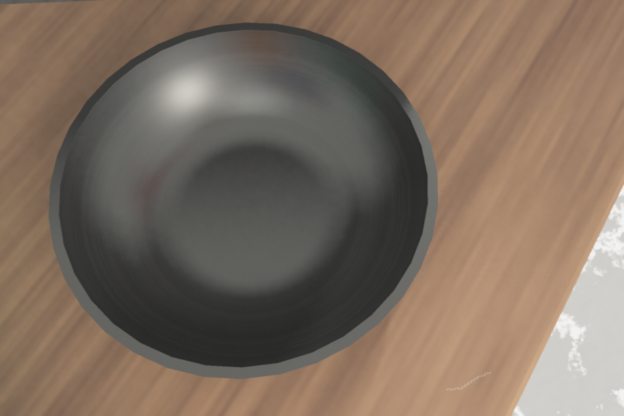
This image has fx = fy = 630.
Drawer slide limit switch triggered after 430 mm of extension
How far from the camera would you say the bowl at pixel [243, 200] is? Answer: 213 mm
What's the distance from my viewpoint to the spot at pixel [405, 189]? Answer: 197 mm
